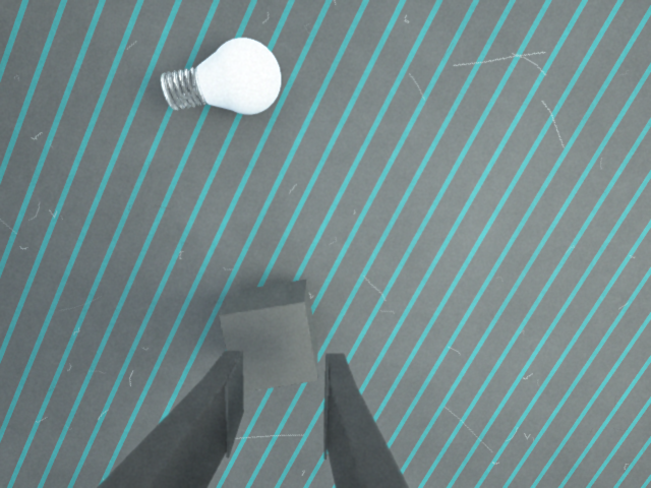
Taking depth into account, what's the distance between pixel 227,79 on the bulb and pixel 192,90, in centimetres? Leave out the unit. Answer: 1.6
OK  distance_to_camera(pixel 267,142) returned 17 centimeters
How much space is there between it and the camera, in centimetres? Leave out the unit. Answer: 17
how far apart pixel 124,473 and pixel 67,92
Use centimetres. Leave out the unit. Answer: 16.6
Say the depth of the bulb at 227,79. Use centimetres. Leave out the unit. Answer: 13.9
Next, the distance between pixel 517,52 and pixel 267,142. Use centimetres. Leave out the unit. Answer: 12.1
